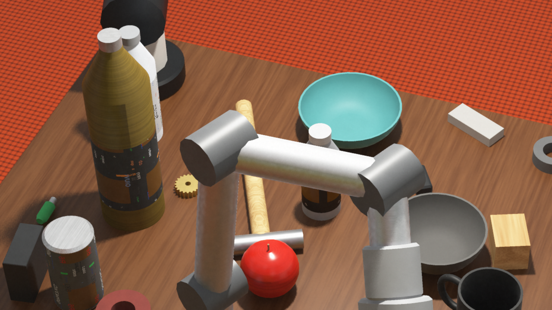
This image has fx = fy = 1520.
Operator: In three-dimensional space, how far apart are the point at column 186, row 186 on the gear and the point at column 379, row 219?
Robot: 53 cm
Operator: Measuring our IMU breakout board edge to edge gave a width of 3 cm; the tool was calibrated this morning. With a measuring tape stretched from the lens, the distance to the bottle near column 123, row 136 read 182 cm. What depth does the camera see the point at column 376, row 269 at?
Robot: 153 cm
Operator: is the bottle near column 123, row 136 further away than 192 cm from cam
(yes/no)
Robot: no
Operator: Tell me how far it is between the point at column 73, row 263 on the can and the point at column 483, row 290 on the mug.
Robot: 48 cm
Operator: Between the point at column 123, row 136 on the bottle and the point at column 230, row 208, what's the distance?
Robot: 29 cm
